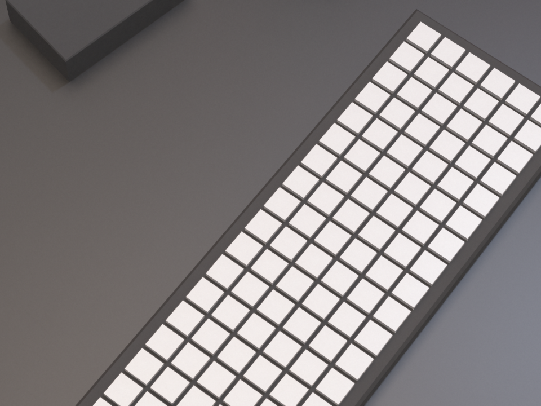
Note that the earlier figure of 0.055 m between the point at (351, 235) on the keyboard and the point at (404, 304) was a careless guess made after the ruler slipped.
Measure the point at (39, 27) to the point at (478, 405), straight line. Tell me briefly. Roughly 0.363 m.
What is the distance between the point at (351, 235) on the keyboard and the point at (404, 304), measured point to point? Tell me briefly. That's roughly 0.054 m.
